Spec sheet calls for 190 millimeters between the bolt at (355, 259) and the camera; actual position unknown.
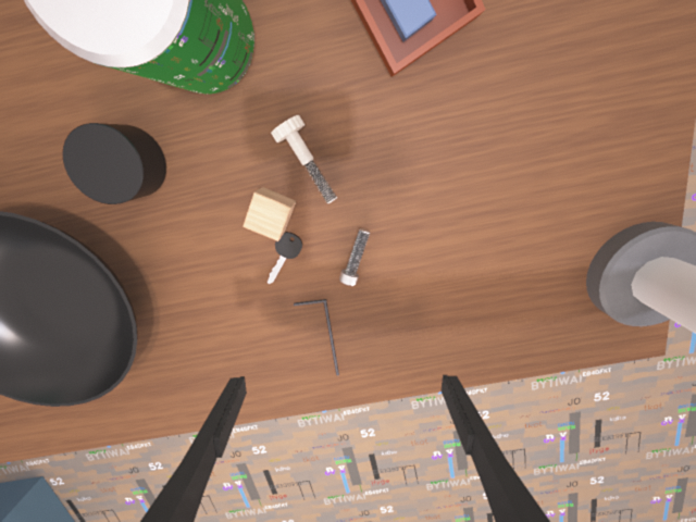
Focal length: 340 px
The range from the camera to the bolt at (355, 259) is 284 millimeters.
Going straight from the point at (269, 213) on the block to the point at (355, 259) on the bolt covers 79 millimeters.
